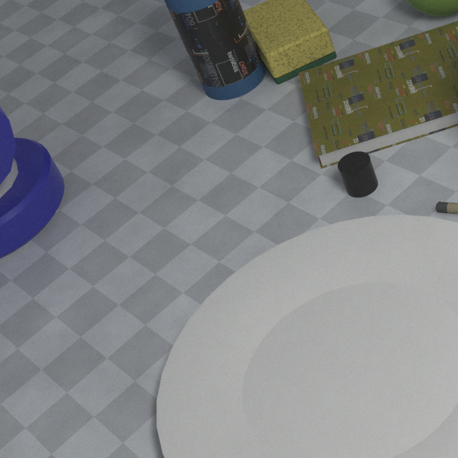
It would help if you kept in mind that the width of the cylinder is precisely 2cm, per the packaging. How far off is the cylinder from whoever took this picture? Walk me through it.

Real span ~ 2.0 cm (your figure)
Endpoints: (342, 179), (373, 169)
Apparent span = sqrt((373 - 342)**2 + (179 - 169)**2) = 33 px
Focal length ~ 1080 px
Depth = focal length * real span / apparent span = 1080 * 2.0 / 33 = 65.5 cm
